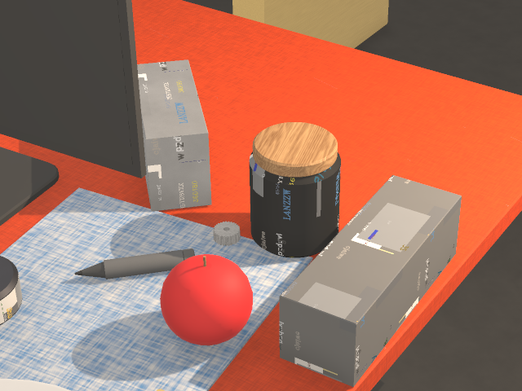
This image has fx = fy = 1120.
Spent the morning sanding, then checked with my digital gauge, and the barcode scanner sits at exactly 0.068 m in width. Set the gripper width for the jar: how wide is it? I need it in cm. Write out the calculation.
Depth ≈ 108.6 cm
Edges: (249, 190), (339, 190)
Size in pixels = 339 - 249 = 90 px
True size = depth · size in pixels / focal length = 108.6 · 90 / 1120 = 8.7 cm
